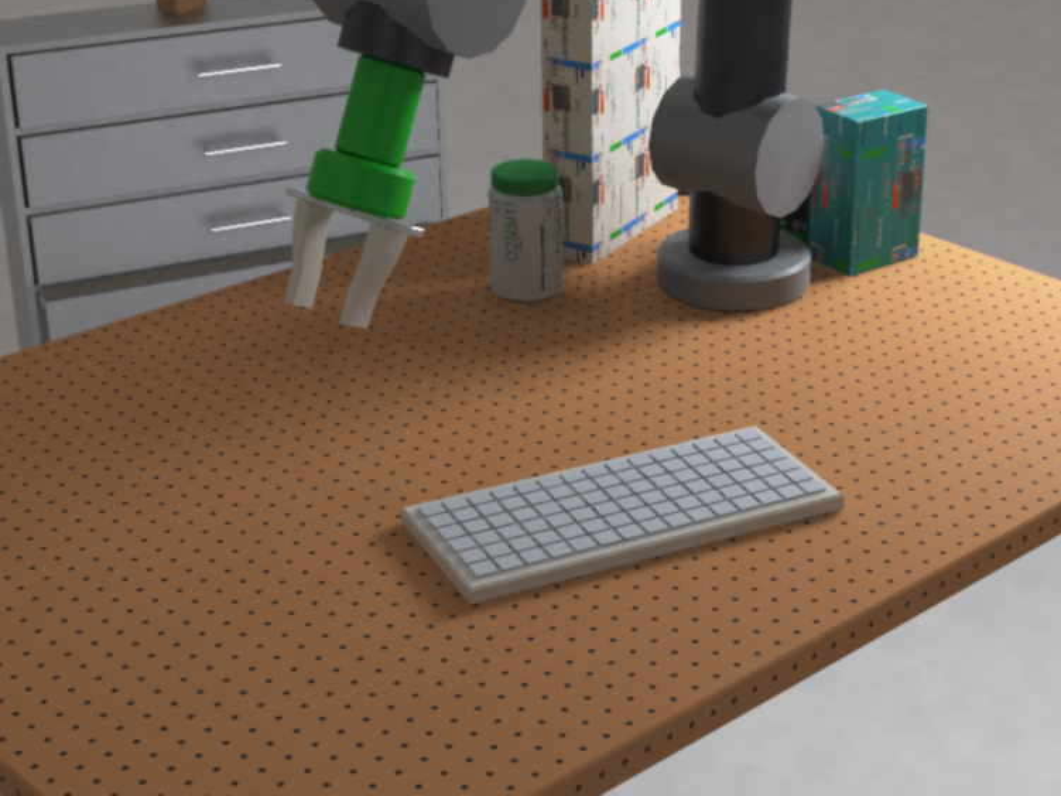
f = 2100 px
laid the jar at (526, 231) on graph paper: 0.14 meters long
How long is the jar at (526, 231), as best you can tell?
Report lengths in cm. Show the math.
Real size ≈ 14.0 cm (as stated)
No estimate is needed, so the answer is 14.0 cm.
